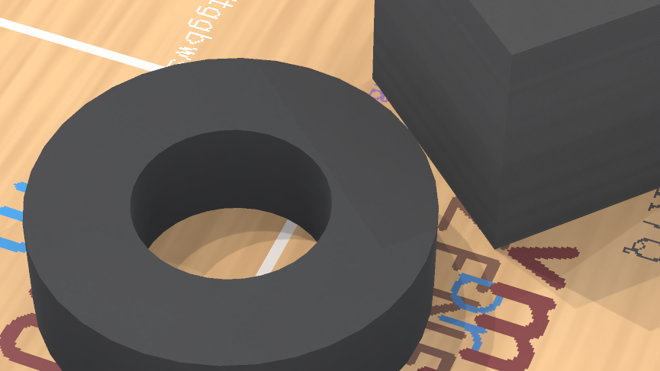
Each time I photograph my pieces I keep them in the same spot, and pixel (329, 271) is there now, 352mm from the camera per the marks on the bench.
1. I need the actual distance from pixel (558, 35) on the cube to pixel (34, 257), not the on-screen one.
88mm
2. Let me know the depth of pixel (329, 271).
352mm
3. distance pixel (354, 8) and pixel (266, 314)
92mm
